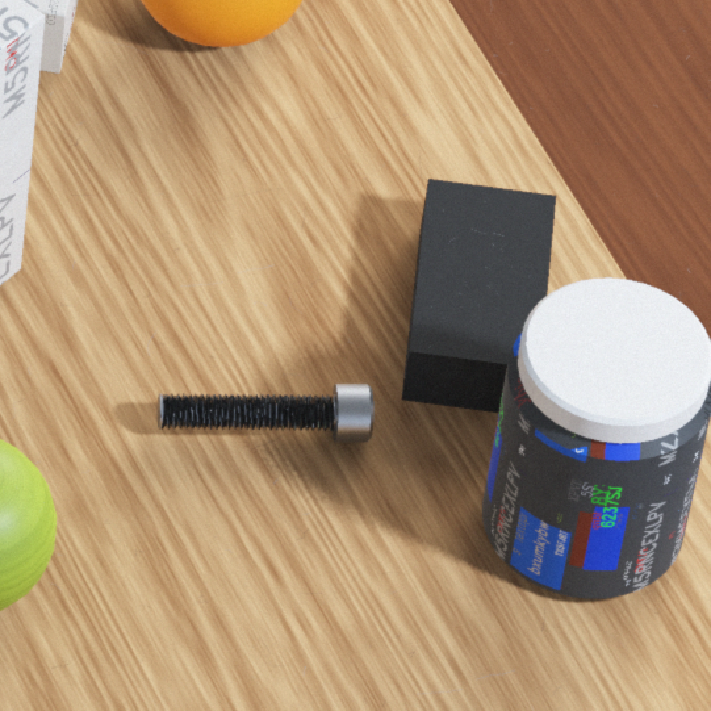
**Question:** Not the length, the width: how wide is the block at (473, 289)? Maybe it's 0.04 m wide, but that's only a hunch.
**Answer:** 0.05 m

